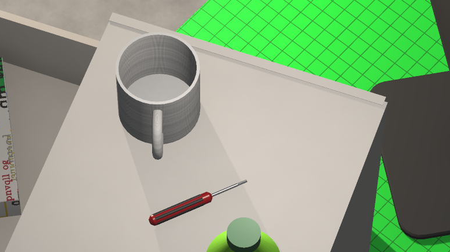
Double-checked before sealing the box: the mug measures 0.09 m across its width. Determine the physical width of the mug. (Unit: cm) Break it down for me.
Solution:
Physical size = 9.0 cm (given)
There's nothing to calculate: the width is 9.0 cm.
